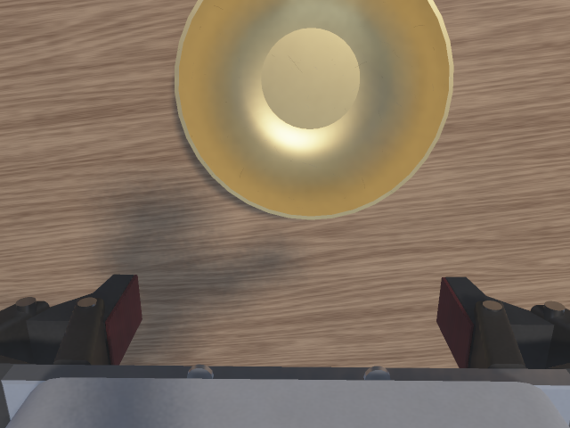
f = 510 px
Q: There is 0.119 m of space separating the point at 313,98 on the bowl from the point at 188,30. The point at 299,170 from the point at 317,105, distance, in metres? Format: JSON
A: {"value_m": 0.056}
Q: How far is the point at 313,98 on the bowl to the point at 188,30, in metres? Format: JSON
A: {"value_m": 0.119}
